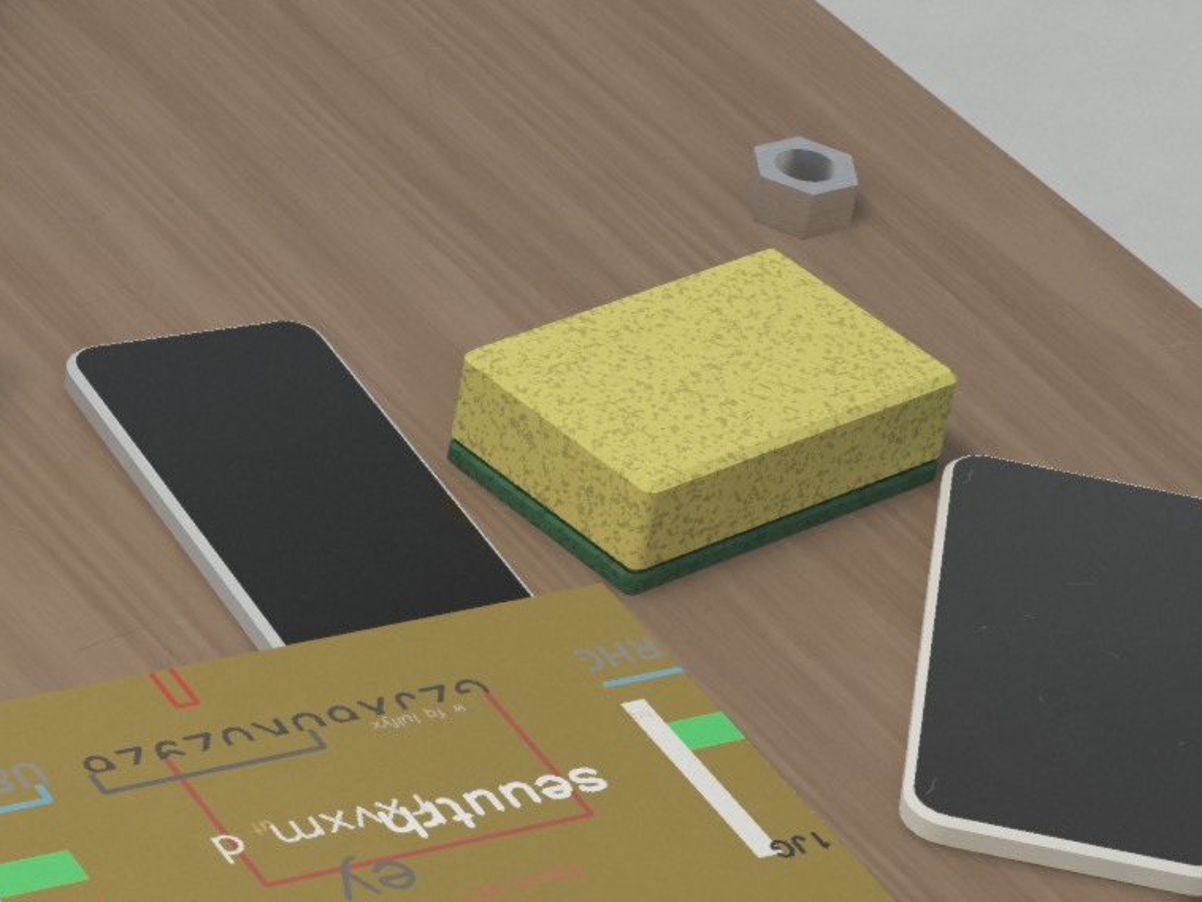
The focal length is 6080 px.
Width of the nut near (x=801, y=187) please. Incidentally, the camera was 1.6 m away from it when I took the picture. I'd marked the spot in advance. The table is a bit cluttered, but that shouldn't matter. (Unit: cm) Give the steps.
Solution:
Distance ≈ 160.0 cm, as given
Edges: (749, 177), (853, 198)
Apparent size = √((853 - 749)² + (198 - 177)²) = 106 px
Physical size = distance × apparent size / focal length = 160.0 × 106 / 6080 = 2.8 cm
